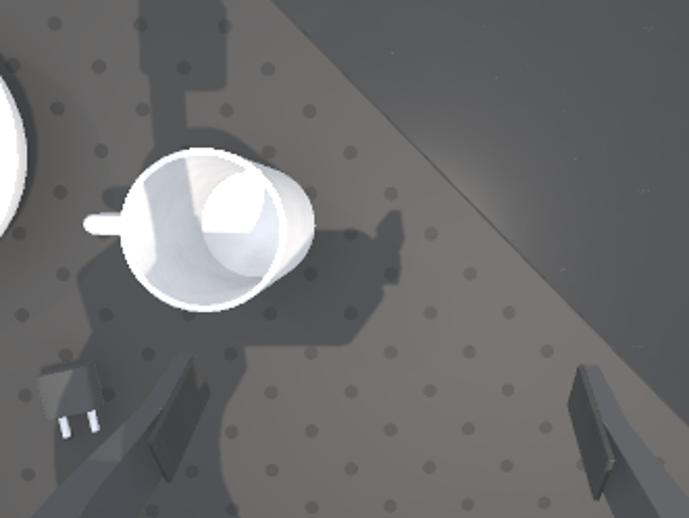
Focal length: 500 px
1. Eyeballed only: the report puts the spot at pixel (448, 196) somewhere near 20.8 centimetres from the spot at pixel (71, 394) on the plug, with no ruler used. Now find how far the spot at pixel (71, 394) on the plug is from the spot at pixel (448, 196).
Just about 27.7 centimetres.
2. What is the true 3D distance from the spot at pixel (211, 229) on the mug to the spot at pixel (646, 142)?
123.8 centimetres
